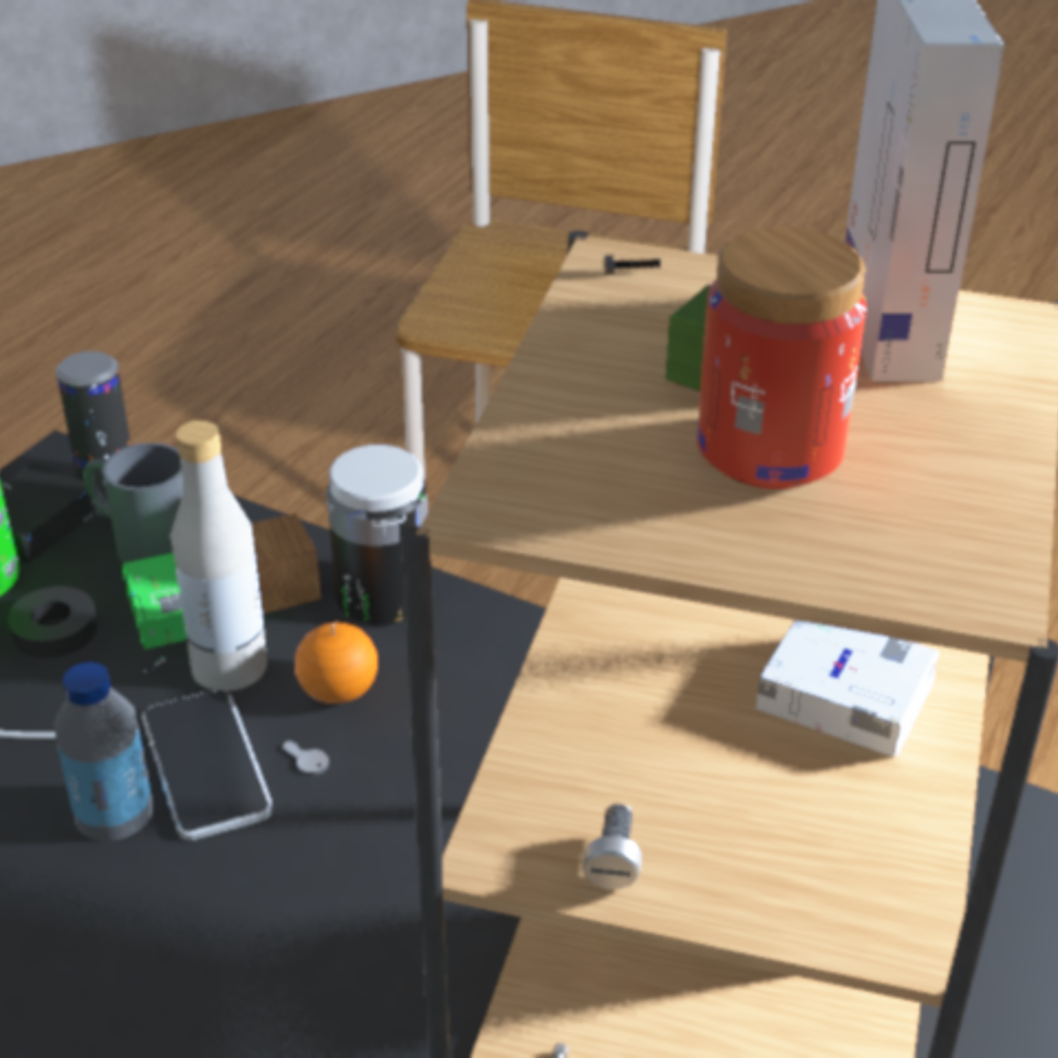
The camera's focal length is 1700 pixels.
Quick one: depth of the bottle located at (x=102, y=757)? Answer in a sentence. Along the camera's viewing axis, the bottle located at (x=102, y=757) is 1.185 m out.
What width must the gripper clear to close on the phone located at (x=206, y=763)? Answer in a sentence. The span of the phone located at (x=206, y=763) from edge to edge is 0.068 m.
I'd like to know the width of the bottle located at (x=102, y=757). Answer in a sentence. In reality, the bottle located at (x=102, y=757) is 0.053 m wide.
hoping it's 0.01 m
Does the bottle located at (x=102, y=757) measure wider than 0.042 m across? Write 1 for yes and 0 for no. 1
